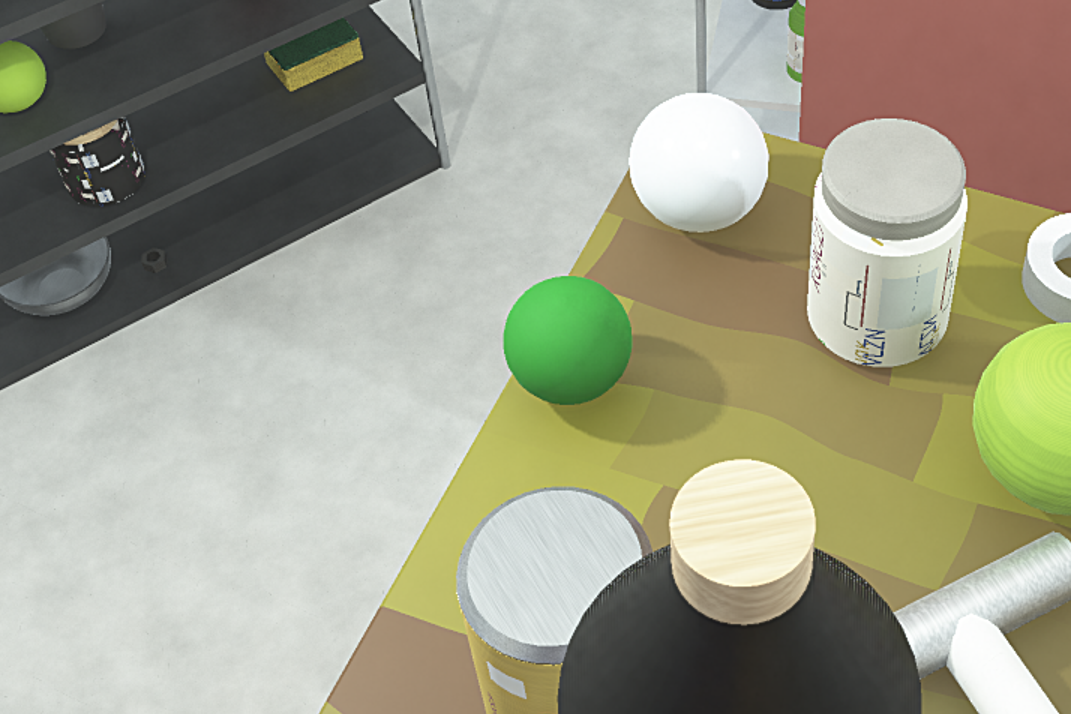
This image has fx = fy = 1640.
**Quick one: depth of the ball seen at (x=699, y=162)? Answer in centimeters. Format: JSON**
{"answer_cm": 75.4}

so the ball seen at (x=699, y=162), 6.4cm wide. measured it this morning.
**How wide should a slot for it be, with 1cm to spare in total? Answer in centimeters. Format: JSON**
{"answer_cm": 7.4}

